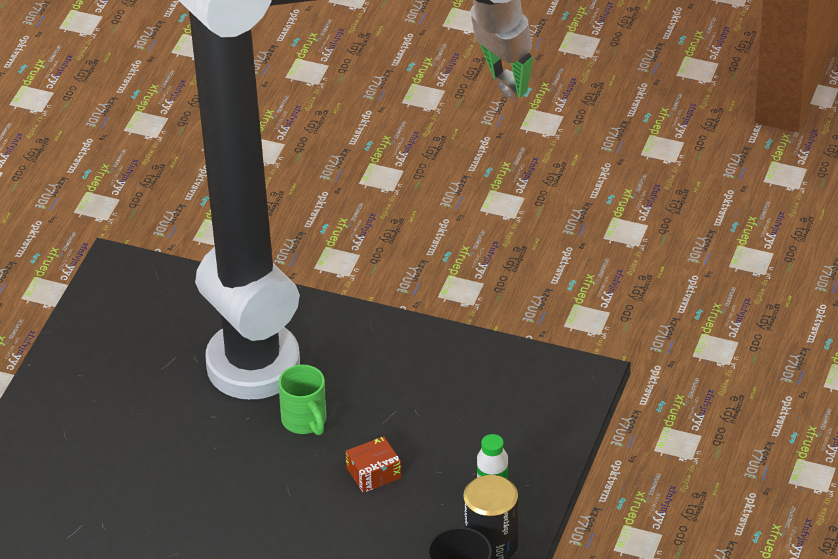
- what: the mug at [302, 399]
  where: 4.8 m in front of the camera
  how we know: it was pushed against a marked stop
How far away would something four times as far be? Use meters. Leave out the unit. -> 19.2
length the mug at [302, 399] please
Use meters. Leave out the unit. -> 0.1
